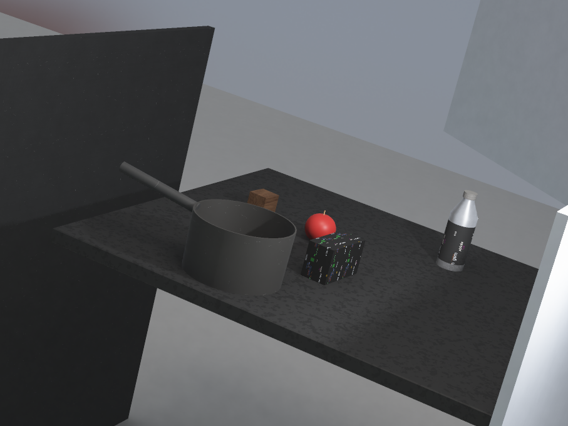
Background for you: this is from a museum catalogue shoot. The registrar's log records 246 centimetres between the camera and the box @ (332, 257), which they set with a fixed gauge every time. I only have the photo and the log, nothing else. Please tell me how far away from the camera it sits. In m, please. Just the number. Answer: 2.46
